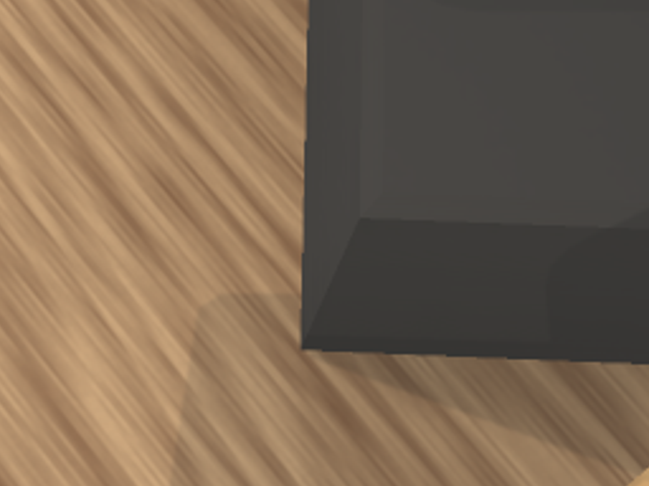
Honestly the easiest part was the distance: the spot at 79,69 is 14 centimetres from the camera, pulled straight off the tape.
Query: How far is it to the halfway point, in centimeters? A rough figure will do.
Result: 7 centimetres
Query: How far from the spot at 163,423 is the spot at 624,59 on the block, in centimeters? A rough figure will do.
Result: 7 centimetres
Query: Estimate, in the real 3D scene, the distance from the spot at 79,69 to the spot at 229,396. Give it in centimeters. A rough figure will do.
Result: 5 centimetres
